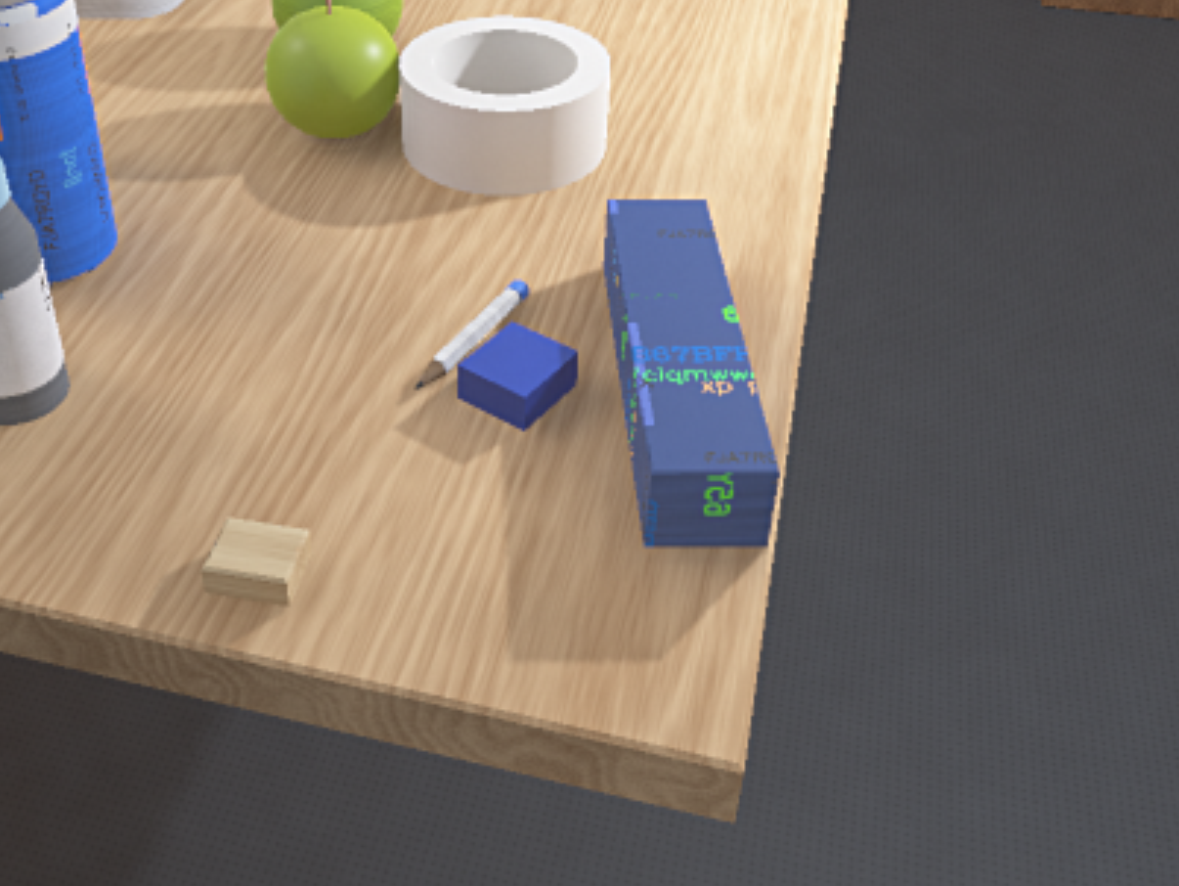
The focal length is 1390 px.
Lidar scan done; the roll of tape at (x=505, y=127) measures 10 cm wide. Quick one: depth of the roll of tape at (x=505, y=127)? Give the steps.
Real size = 10.0 cm (from the question)
Endpoints: (403, 107), (605, 107)
Size in the image = 605 - 403 = 202 px
Distance from the camera = focal length * real size / size in the image = 1390 * 10.0 / 202 = 68.8 cm
